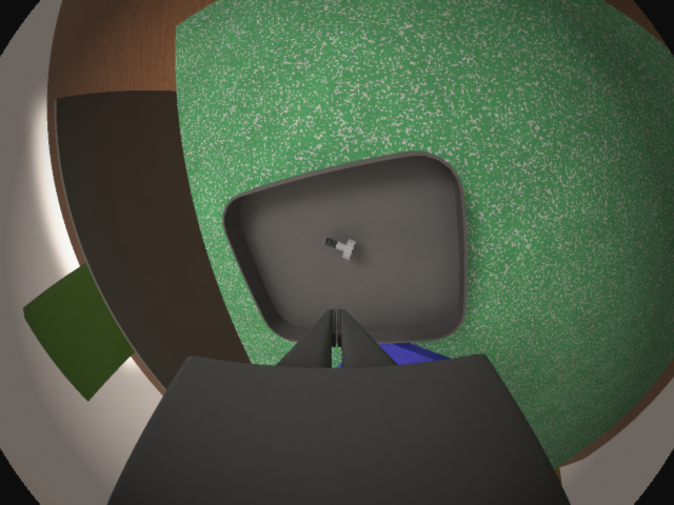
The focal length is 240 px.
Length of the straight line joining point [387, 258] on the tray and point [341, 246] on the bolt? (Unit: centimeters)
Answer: 4.7 cm
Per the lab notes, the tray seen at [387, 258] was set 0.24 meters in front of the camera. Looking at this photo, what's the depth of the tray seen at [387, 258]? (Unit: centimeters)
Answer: 24 cm
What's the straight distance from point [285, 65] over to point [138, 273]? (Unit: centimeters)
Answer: 50.5 cm
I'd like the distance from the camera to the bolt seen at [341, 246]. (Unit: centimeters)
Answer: 23.2 cm
